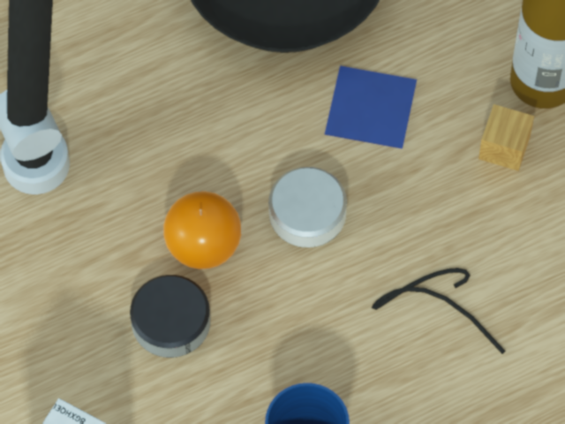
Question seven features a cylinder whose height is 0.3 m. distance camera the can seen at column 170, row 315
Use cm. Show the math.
True size ≈ 8.5 cm
Opposite edges: (130, 316), (210, 316)
Size in the image = 210 − 130 = 80 px
Focal length ≈ 2210 px
Distance from the camera = focal length × true size ÷ size in the image = 2210 × 8.5 ÷ 80 = 234.8 cm
